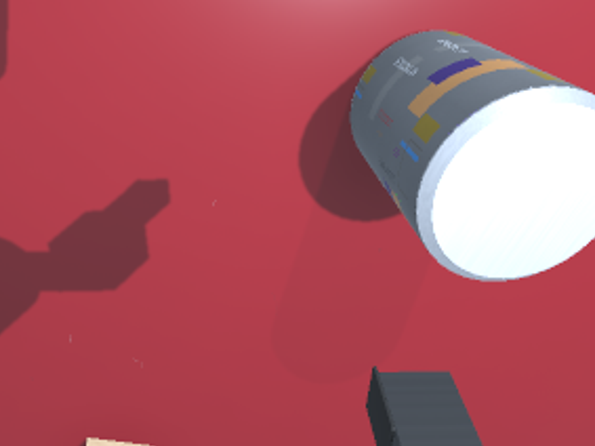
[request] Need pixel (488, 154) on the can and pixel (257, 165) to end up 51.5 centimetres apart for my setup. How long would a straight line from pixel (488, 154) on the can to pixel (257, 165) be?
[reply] 13.6 centimetres
